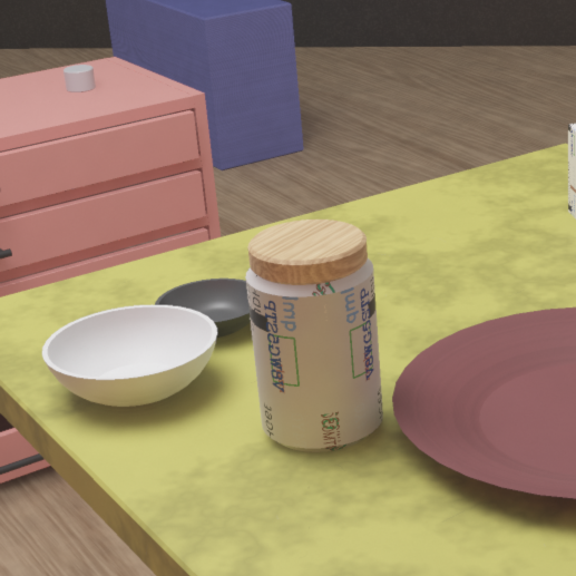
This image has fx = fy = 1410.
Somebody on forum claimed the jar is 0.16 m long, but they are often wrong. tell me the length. 0.14 m.
